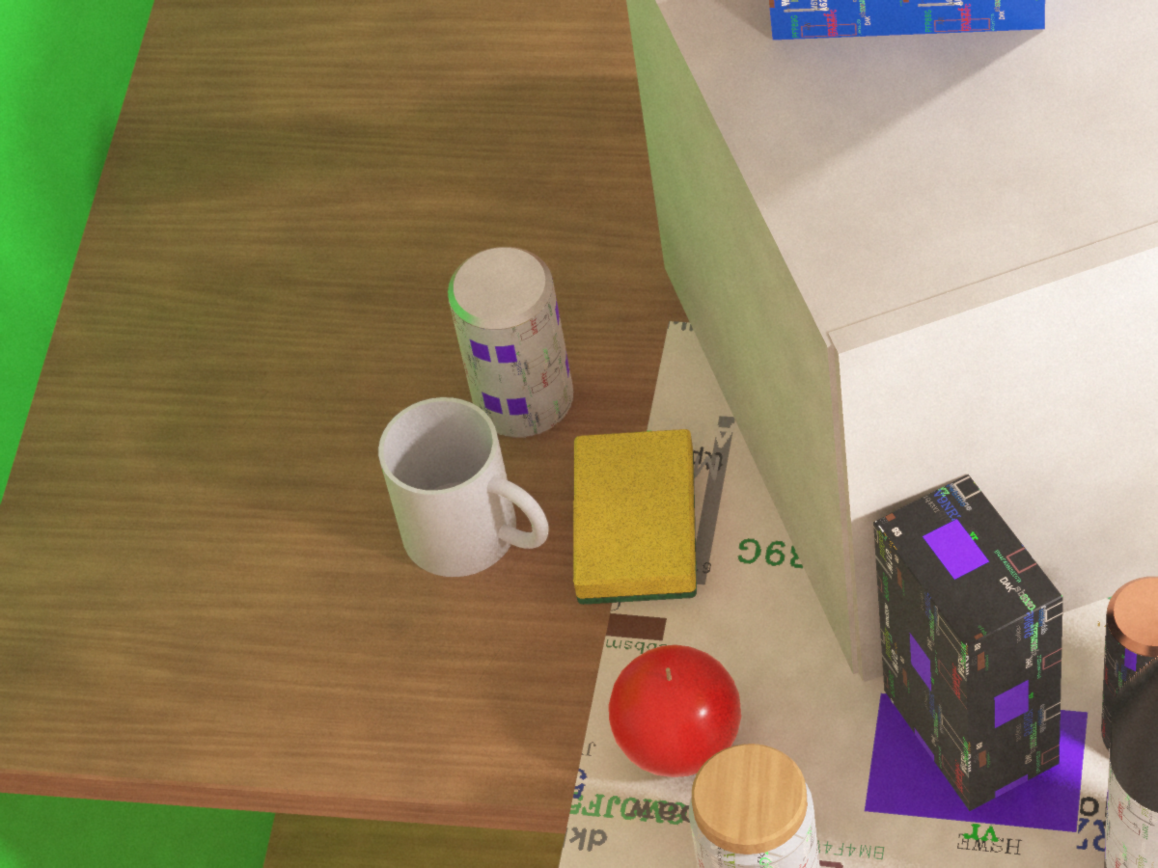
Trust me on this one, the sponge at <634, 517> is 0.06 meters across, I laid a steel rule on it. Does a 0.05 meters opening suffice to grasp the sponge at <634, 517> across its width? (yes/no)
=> No.
